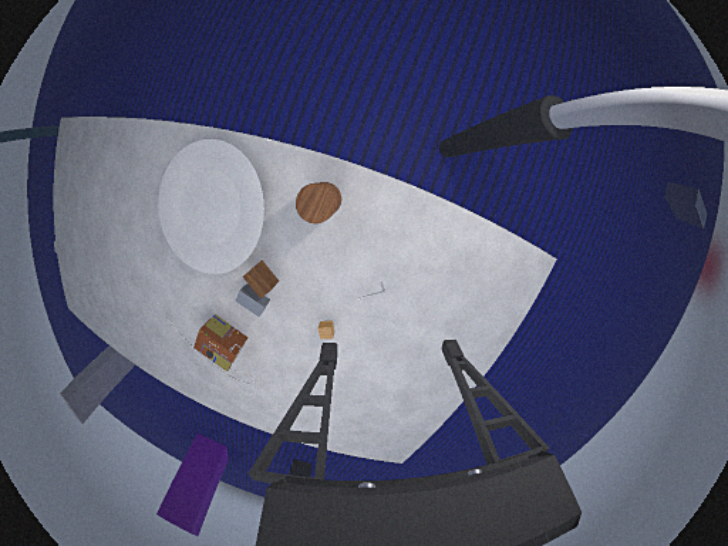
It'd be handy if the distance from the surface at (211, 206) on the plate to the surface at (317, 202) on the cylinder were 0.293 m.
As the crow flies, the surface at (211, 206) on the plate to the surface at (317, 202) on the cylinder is 0.244 m.
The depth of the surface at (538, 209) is 1.13 m.
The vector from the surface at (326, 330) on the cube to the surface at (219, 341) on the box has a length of 0.235 m.
